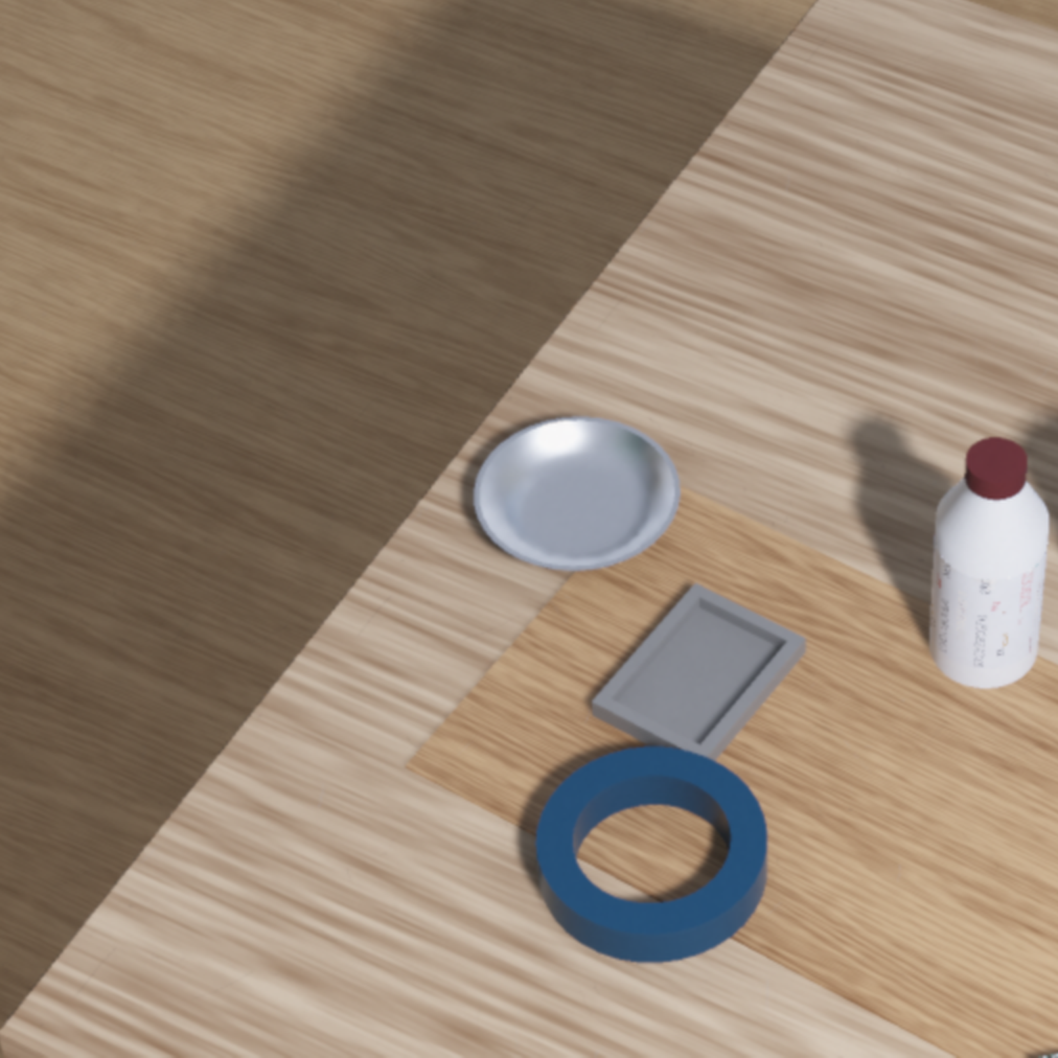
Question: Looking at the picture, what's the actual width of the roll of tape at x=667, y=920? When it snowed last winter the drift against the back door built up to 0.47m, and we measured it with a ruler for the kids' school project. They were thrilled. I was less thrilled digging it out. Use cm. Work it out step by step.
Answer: Depth ≈ 171.2 cm
Edge pixels: (537, 855), (767, 855)
Apparent span = 767 - 537 = 230 px
Focal length ≈ 3580 px
Actual span = depth · apparent span / focal length = 171.2 · 230 / 3580 = 11.0 cm
